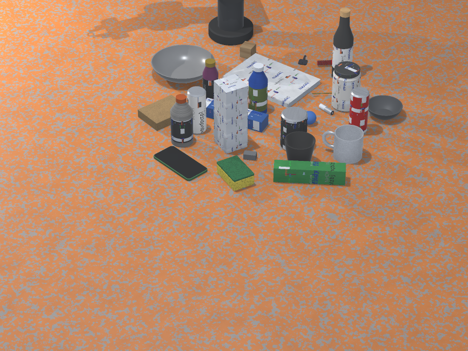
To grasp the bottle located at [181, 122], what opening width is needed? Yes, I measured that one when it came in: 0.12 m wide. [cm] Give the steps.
True size = 12.0 cm (from the question)
Answer: 12.0 cm
